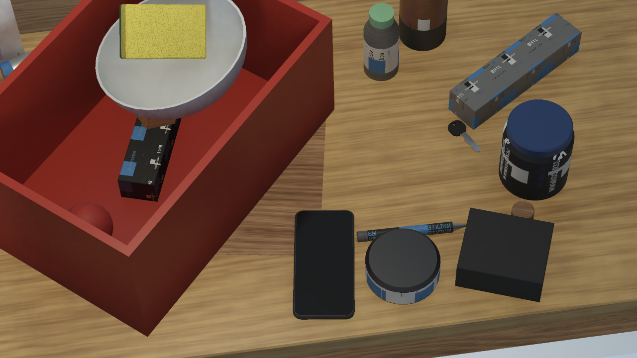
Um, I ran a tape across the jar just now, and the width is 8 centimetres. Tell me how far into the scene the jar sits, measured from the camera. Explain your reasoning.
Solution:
True span ≈ 8.0 cm, as given
Opposite edges: (501, 145), (571, 154)
Span in pixels = √((571 − 501)² + (154 − 145)²) = 71 px
Focal length ≈ 1570 px
Depth = focal length × true span / span in pixels = 1570 × 8.0 / 71 = 176.9 cm
